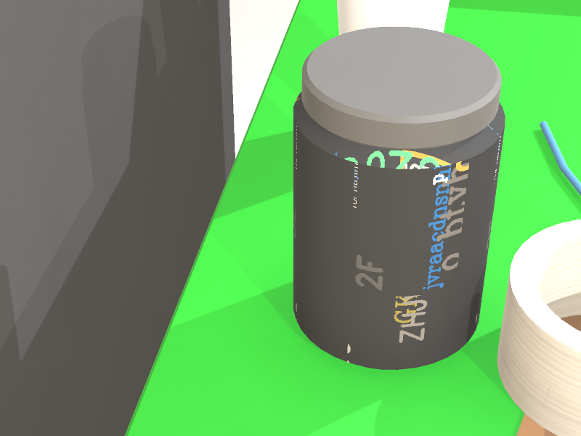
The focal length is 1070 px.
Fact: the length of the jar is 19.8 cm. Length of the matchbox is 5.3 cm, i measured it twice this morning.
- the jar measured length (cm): 19.8
